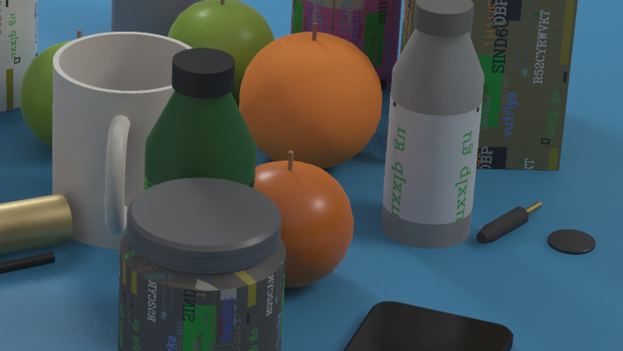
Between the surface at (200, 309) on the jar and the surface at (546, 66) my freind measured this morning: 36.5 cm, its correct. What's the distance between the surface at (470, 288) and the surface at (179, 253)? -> 24.6 cm.
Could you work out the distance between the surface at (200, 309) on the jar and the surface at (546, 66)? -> 36.5 cm.
